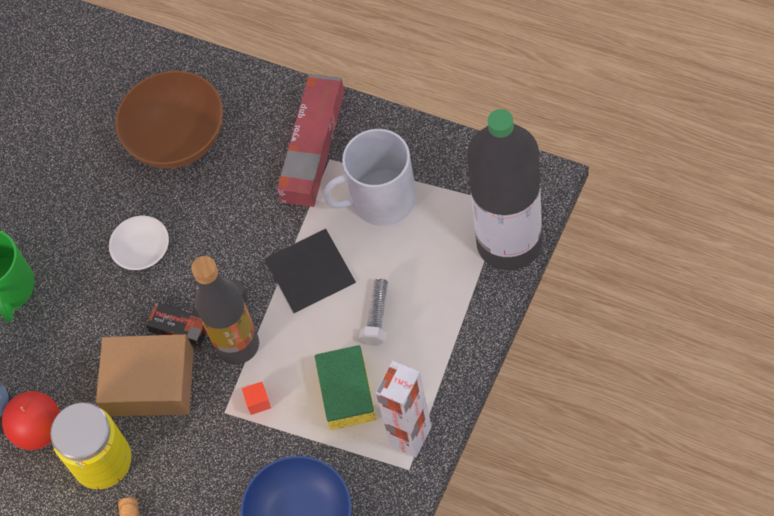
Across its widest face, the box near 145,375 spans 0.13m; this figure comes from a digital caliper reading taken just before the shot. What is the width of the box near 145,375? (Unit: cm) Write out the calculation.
True size = 13.0 cm, as given
There's nothing to calculate: the width is 13.0 cm.
